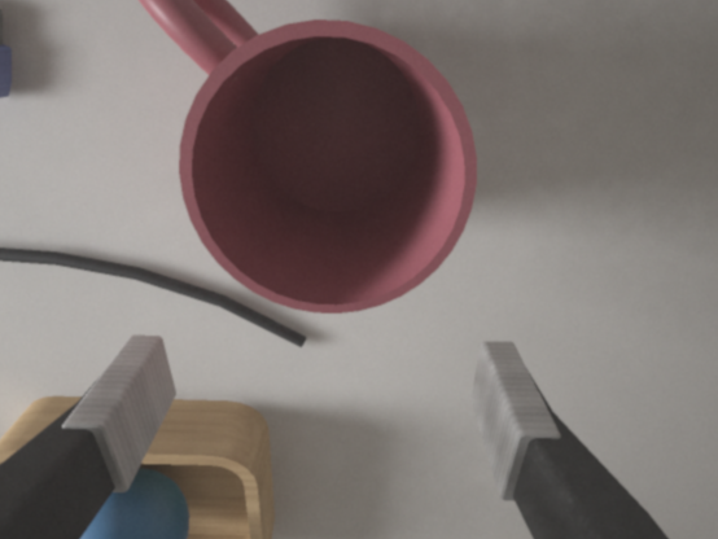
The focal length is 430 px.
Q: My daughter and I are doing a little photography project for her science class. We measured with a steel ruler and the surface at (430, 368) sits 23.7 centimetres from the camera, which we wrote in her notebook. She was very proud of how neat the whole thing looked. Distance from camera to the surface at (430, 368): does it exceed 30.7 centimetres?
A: No
